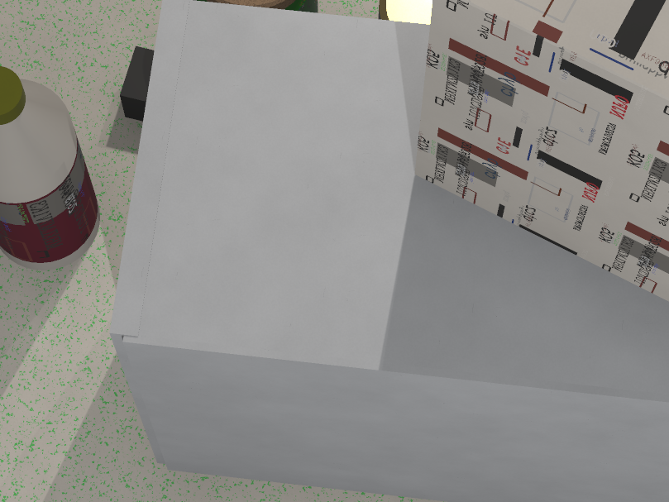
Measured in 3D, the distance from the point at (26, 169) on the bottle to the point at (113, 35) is 0.222 m.
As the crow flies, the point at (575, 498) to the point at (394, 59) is 0.309 m.
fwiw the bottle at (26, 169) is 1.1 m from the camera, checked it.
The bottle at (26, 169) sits 1.1 m from the camera.
